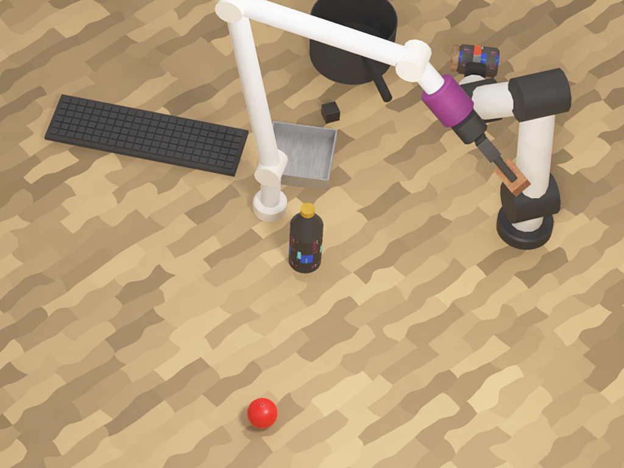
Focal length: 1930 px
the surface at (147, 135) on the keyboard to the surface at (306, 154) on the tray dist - 1.2 ft.
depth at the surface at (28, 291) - 13.2 ft.
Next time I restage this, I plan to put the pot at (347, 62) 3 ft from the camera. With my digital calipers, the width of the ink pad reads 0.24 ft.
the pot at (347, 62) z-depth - 14.3 ft.
